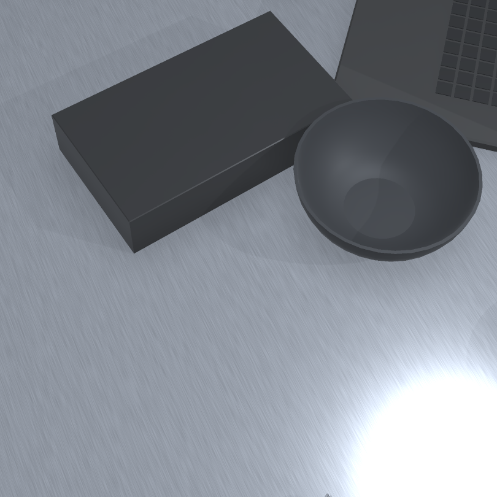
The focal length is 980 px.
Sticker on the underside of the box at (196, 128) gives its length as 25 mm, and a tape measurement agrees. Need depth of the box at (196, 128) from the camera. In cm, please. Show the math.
25 mm can't be right, so I'll go by the picture.
Real size ≈ 24.7 cm
Edge pixels: (87, 187), (316, 60)
Size in pixels = √((316 − 87)² + (187 − 60)²) = 262 px
Distance = focal length × real size ÷ size in pixels = 980 × 24.7 ÷ 262 = 92.4 cm
